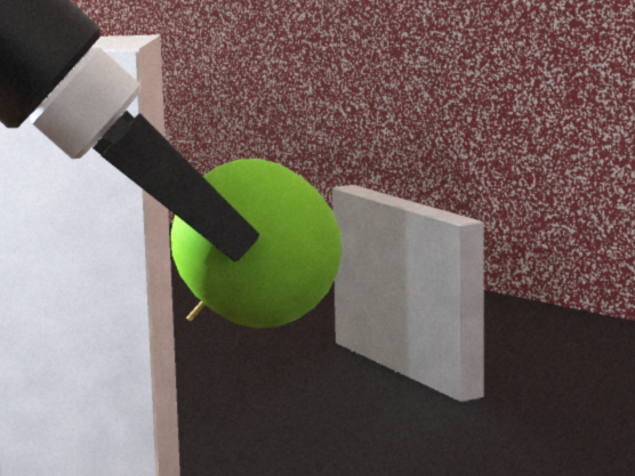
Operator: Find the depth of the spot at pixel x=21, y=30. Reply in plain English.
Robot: Roughly 64.7 centimetres.
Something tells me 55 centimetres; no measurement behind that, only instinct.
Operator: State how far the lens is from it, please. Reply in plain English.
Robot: Roughly 64.7 centimetres from the viewpoint.
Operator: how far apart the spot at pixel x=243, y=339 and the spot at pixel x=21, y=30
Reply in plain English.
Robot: Just about 345.3 centimetres.
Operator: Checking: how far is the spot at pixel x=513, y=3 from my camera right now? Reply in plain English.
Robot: The depth is 430 centimetres.
